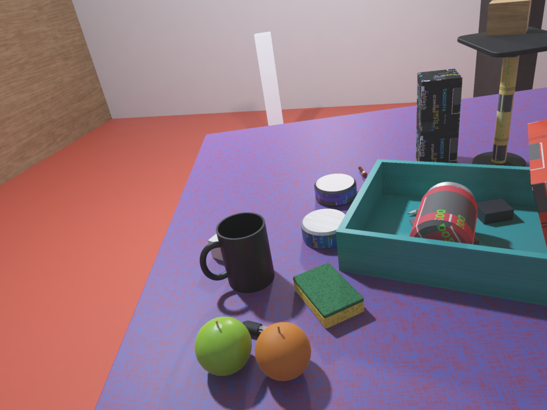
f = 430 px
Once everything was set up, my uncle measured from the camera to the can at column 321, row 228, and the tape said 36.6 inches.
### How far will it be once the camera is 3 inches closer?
That comes to 33.6 inches.

